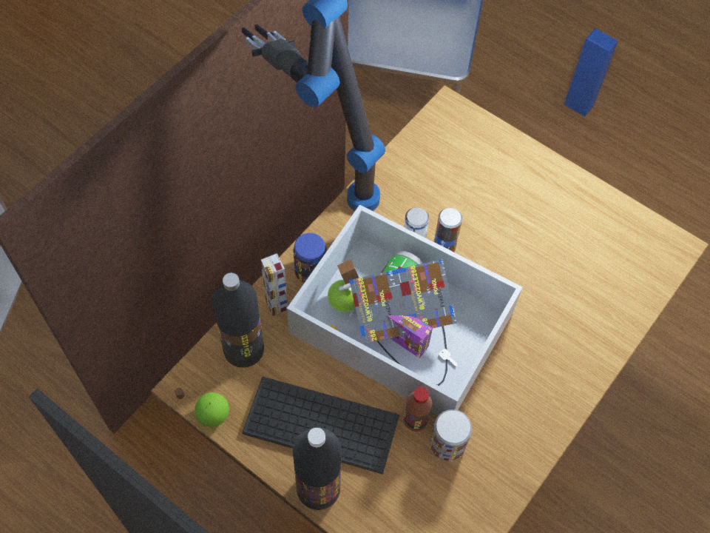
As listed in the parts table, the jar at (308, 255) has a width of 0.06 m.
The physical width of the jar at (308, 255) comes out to 0.06 m.
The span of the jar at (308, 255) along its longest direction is 0.09 m.
